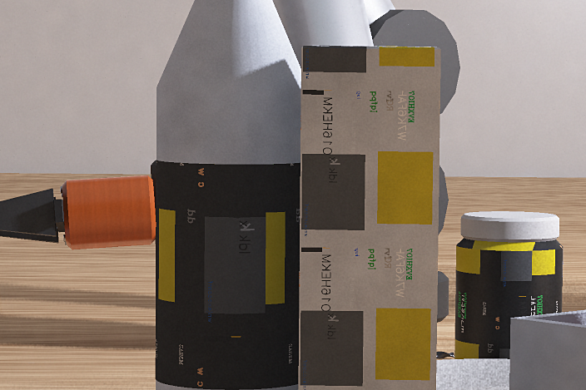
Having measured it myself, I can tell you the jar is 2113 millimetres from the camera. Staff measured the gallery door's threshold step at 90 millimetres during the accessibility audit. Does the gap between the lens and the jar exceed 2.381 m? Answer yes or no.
No.
